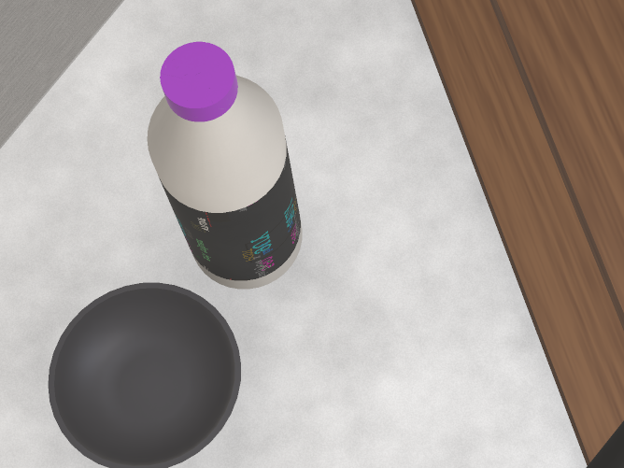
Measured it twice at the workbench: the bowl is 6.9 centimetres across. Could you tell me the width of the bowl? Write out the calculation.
Real size = 6.9 cm (as stated)
Answer: 6.9 cm
